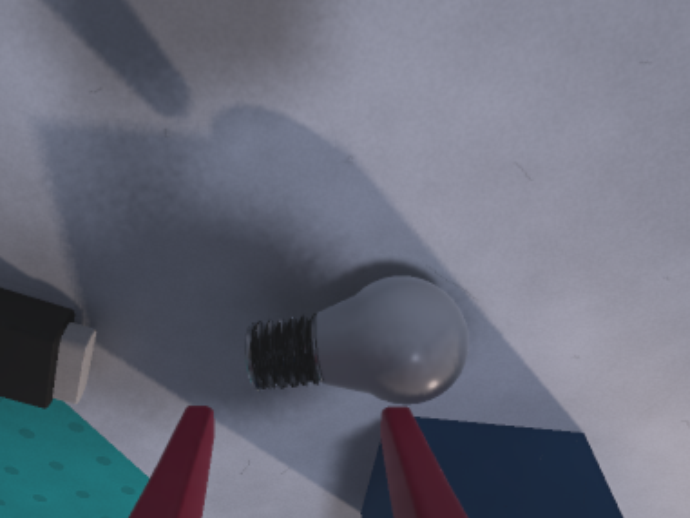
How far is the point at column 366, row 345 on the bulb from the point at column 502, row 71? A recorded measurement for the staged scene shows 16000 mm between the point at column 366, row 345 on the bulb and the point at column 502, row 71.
That 16000 mm doesn't fit this picture. I'd estimate 59 mm.
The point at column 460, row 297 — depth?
Around 131 mm.
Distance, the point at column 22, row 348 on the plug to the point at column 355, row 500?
About 126 mm, straight-line.
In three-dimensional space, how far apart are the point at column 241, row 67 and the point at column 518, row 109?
Roughly 54 mm in a straight line.
